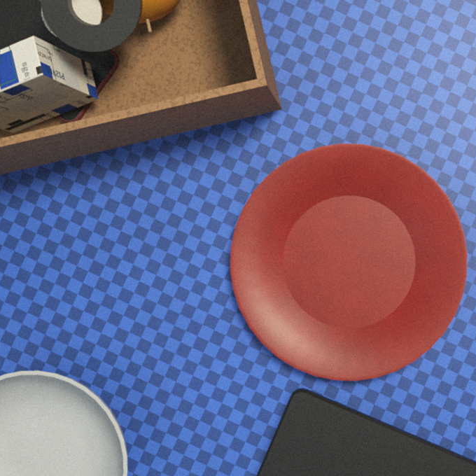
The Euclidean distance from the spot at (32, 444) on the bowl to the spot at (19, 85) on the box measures 29.1 cm.
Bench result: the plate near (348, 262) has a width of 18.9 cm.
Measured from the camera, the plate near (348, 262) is 80.8 cm away.
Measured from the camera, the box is 72 cm away.
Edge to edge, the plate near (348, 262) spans 18.9 cm.
